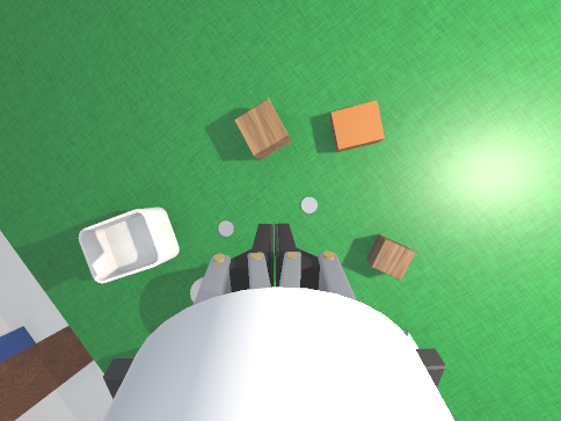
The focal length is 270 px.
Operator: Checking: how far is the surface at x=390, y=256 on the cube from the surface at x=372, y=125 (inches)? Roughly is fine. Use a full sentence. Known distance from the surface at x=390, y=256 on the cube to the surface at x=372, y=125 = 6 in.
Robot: From the surface at x=390, y=256 on the cube to the surface at x=372, y=125 it is 6 in.
